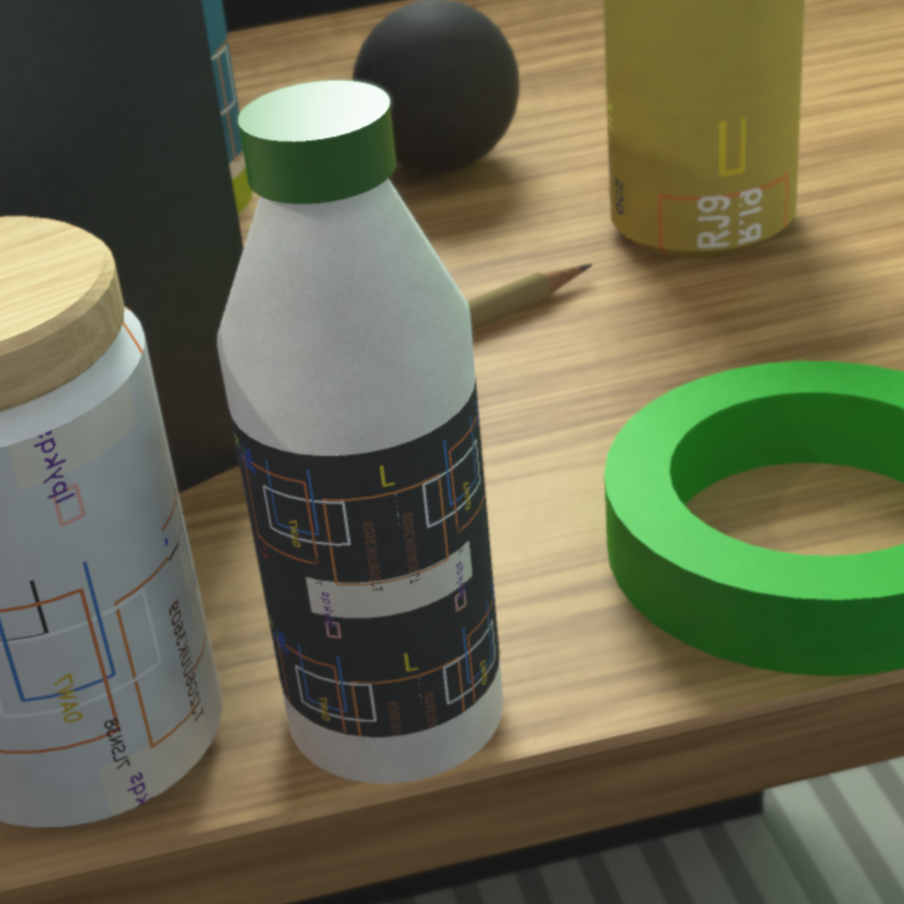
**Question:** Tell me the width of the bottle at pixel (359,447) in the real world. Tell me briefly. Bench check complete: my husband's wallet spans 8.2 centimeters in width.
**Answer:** roughly 5.2 centimeters

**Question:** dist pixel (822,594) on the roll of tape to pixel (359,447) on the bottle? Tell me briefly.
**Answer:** Close to 12.8 centimeters.

